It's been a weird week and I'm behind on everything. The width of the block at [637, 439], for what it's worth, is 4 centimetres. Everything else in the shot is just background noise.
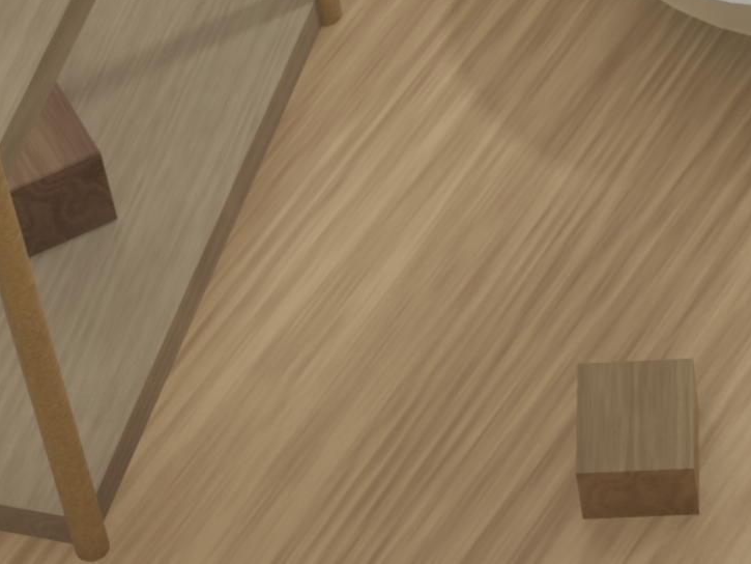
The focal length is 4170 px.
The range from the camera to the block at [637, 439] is 137 centimetres.
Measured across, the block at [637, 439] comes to 4 centimetres.
